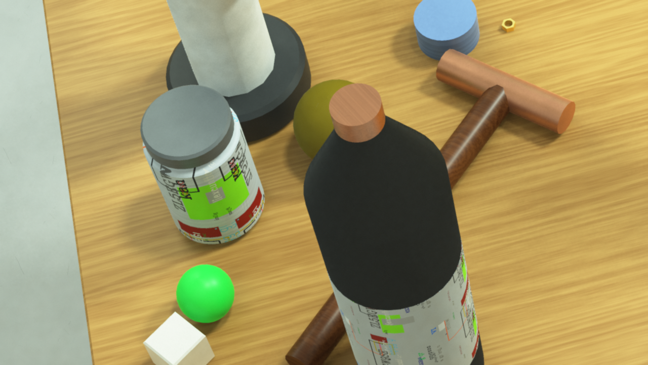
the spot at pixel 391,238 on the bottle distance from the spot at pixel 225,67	35.1 cm
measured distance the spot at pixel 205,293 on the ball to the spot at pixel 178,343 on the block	4.1 cm
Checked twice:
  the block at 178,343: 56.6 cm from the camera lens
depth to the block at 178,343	56.6 cm
